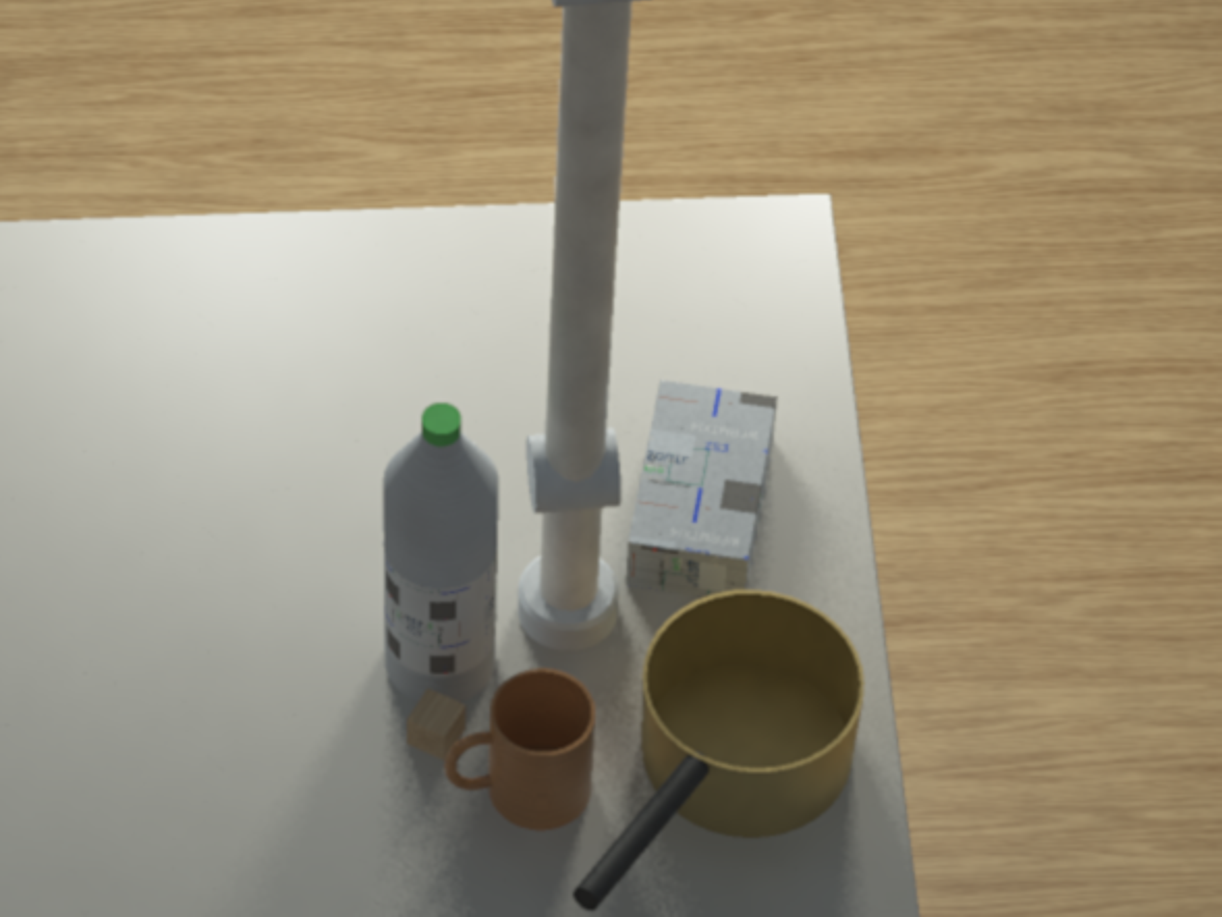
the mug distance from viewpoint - 3.88 m.
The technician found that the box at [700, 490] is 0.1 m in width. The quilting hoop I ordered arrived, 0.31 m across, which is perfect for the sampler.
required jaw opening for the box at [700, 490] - 0.1 m.
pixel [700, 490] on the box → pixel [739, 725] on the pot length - 0.2 m.
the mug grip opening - 0.1 m.
